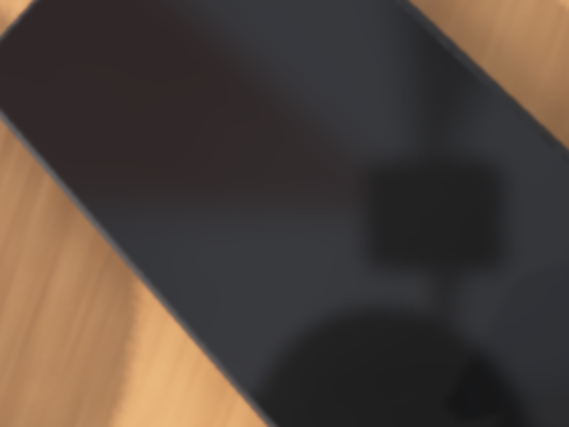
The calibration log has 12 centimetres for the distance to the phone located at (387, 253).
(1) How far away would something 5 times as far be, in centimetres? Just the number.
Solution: 60
